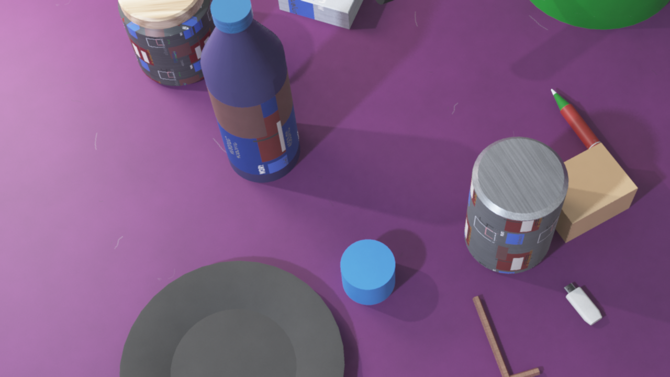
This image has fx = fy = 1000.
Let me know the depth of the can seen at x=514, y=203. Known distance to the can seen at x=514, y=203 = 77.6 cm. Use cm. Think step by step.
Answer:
Depth ≈ 77.6 cm (given)
There's nothing to calculate: the depth is 77.6 cm.
